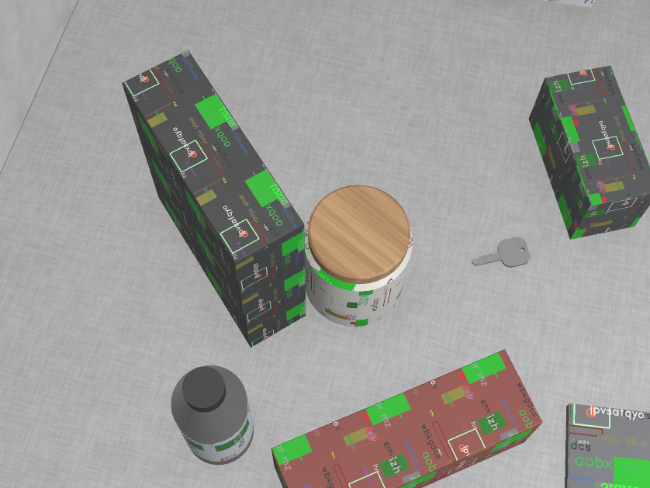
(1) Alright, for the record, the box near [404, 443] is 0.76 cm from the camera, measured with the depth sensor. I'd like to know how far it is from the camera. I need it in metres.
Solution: About 0.76 meters, going by the photo. Is 0.76 cm a typo?
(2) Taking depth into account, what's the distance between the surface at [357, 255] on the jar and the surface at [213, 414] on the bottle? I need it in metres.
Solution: ~0.164 meters
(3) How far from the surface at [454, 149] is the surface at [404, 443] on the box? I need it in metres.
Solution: ~0.308 meters
